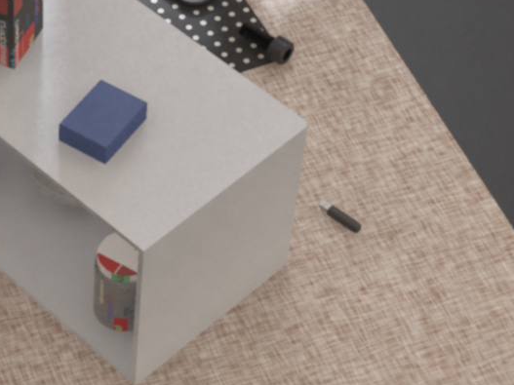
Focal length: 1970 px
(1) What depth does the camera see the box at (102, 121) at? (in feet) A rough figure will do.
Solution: 6 feet
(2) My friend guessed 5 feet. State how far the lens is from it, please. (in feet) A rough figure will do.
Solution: 6 feet
